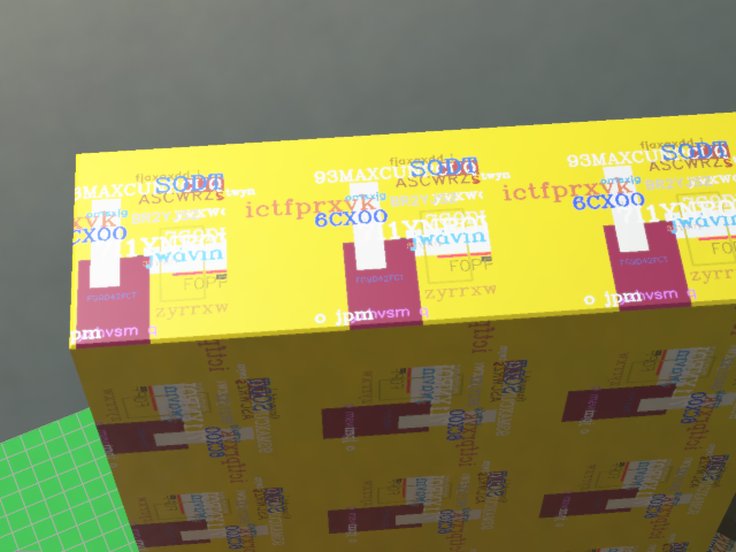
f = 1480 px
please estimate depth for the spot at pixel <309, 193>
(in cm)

roughly 36.4 cm

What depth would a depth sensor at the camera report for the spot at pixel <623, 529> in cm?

roughly 45.8 cm

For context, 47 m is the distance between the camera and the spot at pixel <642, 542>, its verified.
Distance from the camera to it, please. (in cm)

47 m can't be right. It looks like about 46.8 cm.

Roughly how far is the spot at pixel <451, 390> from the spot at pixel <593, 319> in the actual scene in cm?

roughly 4.4 cm

